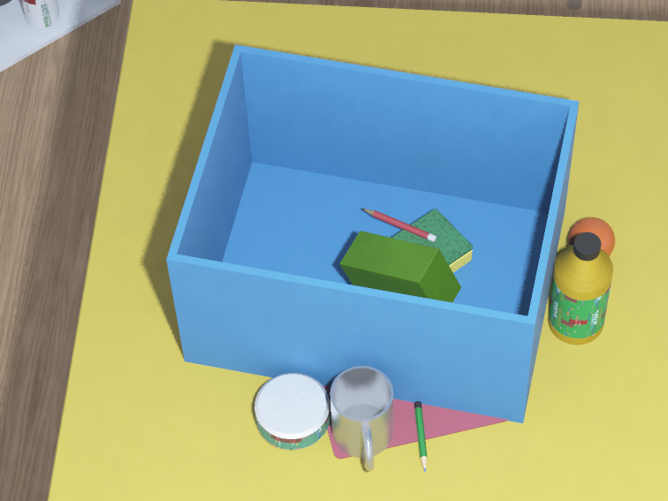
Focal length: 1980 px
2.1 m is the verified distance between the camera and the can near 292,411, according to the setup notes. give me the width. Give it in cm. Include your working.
Distance from the camera = 210.0 cm (given)
Opposite edges: (254, 411), (330, 411)
Size in the image = 330 - 254 = 76 px
Real size = distance from the camera · size in the image / focal length = 210.0 · 76 / 1980 = 8.1 cm
